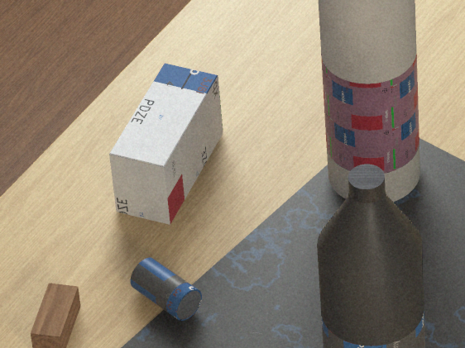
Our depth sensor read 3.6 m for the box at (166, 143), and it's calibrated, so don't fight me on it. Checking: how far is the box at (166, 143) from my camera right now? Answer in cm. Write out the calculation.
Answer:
Distance from the camera ~ 360.0 cm (given)
There's nothing to calculate: the depth is 360.0 cm.
